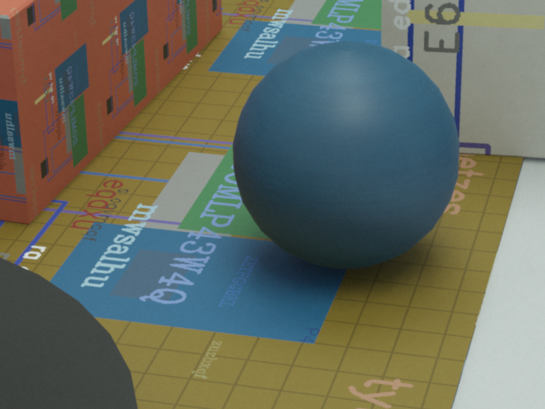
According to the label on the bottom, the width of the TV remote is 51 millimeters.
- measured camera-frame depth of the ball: 462 millimeters
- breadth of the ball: 65 millimeters
